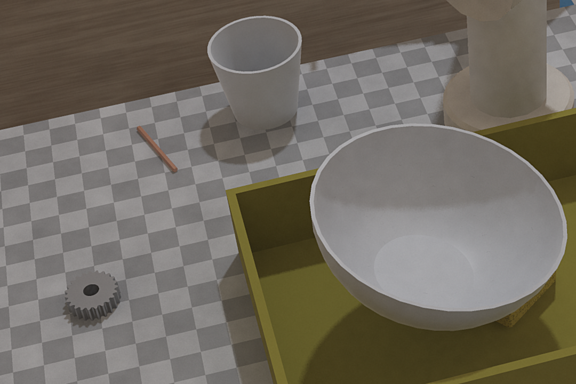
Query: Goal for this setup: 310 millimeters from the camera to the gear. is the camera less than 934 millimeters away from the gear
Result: no
